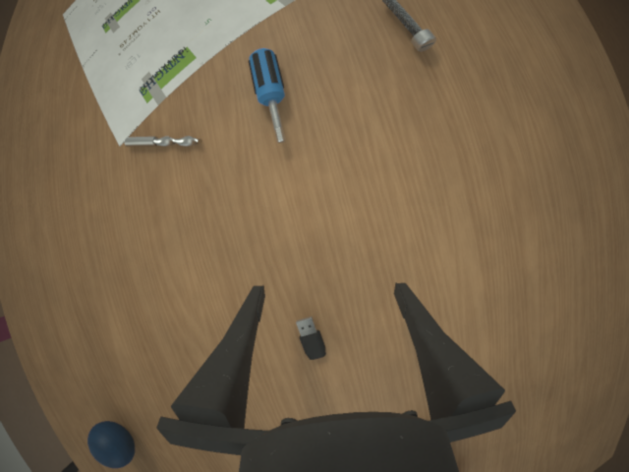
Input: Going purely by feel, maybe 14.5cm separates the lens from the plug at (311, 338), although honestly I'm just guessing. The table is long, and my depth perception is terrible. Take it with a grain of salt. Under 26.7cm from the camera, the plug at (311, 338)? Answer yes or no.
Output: yes
